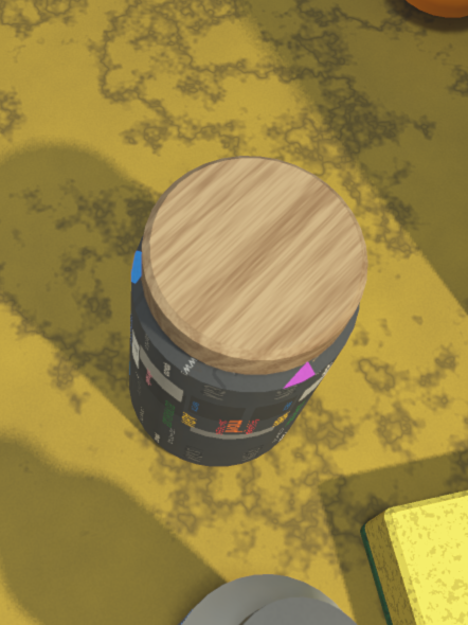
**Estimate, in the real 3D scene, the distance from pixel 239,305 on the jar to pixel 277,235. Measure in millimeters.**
23 mm.

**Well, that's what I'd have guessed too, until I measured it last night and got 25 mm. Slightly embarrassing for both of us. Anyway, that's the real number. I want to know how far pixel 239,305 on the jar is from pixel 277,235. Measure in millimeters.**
25 mm.

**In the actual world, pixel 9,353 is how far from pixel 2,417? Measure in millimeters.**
28 mm.

